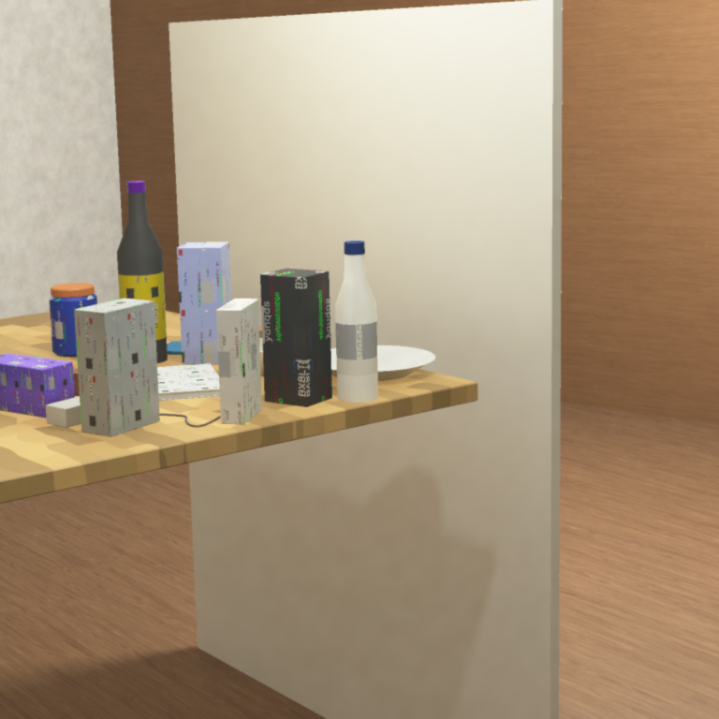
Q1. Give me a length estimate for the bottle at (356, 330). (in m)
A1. 0.23 m

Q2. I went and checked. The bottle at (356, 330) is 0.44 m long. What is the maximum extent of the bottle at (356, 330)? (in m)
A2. 0.44 m

